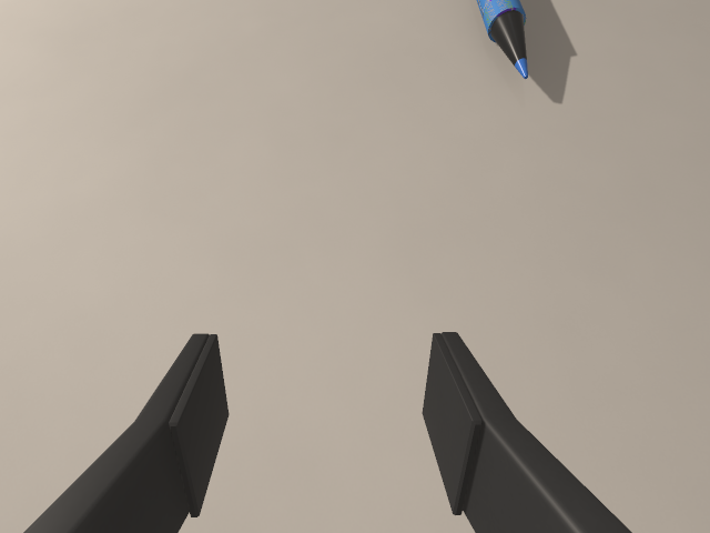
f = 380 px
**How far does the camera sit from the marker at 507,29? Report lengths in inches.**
7.7

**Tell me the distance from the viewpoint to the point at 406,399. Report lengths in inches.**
5.1

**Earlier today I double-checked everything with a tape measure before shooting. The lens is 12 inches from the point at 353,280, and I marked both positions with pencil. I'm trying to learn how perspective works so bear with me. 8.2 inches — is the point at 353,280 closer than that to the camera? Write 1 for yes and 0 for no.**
0

